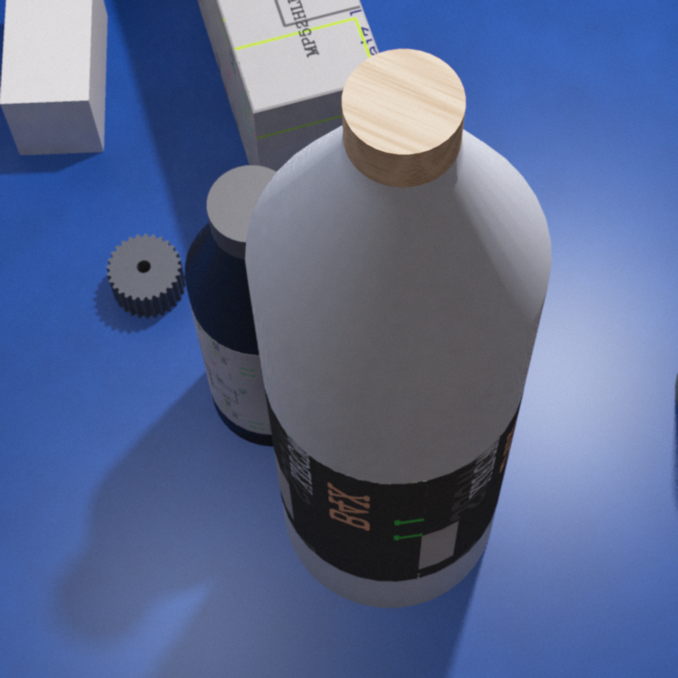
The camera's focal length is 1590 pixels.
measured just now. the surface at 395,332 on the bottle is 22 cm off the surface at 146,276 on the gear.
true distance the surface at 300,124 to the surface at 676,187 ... 14 cm
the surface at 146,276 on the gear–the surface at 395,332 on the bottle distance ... 22 cm
